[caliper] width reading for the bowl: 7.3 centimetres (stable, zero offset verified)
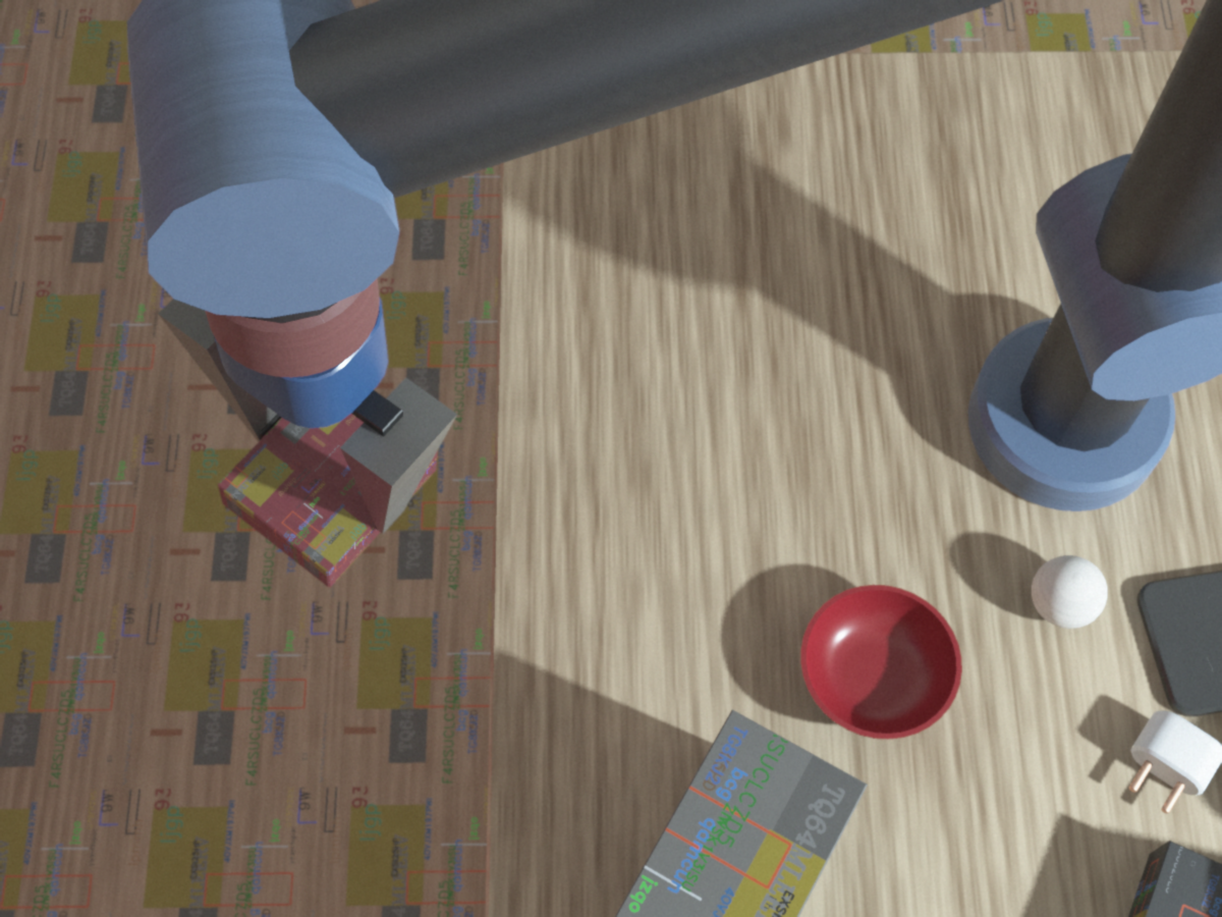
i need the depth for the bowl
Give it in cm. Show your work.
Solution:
Actual size = 7.3 cm, as given
Edges: (800, 662), (961, 662)
Apparent size = 961 − 800 = 161 px
Focal length ≈ 1660 px
Depth = focal length × actual size ÷ apparent size = 1660 × 7.3 ÷ 161 = 75.3 cm
